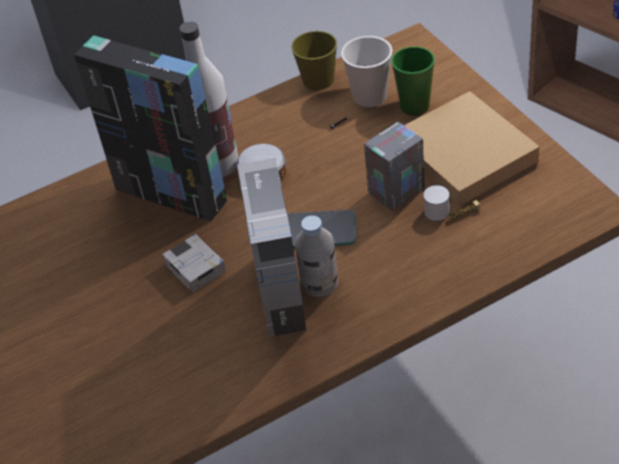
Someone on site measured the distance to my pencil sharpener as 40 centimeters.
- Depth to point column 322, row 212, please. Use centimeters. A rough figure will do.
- 194 centimeters
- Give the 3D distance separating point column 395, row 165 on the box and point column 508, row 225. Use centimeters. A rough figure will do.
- 21 centimeters
